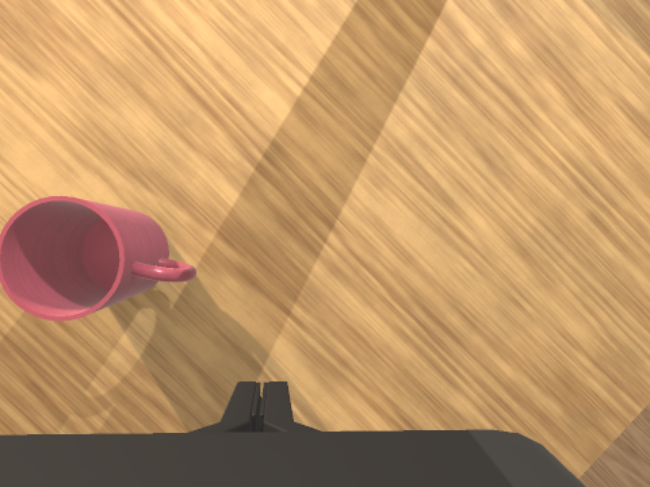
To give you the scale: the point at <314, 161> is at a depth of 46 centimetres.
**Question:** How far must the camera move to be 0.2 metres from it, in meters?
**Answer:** 0.26

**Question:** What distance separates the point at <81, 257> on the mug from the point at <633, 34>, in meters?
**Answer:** 0.716

